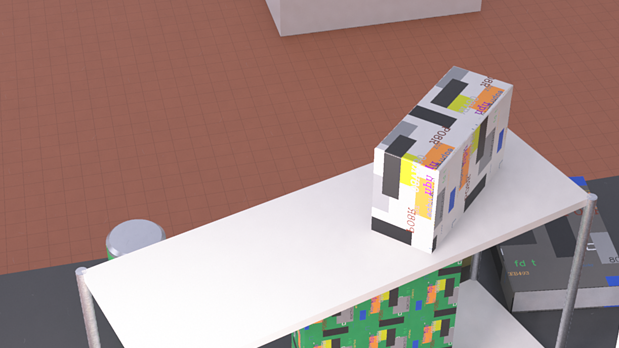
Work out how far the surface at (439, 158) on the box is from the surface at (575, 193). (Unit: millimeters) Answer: 190 mm
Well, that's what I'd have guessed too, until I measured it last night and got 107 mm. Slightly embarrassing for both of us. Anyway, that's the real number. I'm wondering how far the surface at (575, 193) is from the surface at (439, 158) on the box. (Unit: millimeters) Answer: 107 mm
